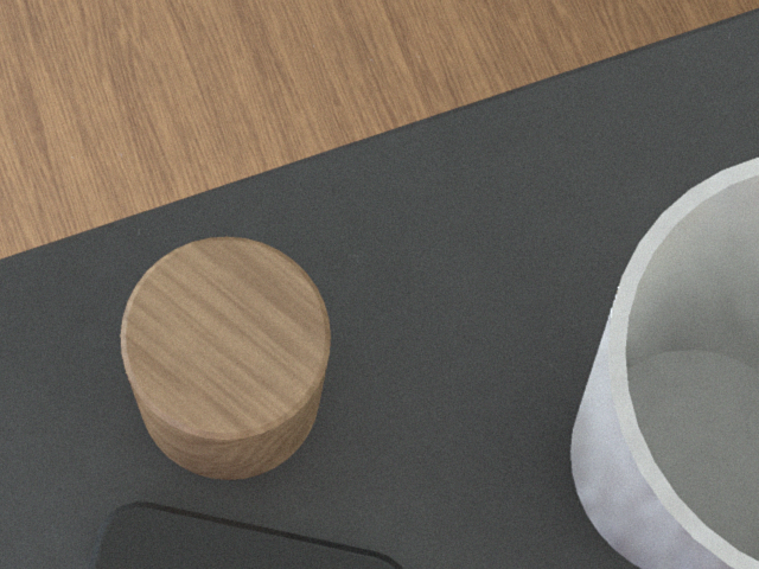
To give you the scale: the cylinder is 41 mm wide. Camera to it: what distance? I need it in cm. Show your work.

True size ≈ 4.1 cm, as given
Edges: (123, 358), (327, 358)
Size in the image = 327 - 123 = 204 px
Focal length ≈ 1480 px
Distance from the camera = focal length * true size / size in the image = 1480 * 4.1 / 204 = 29.7 cm
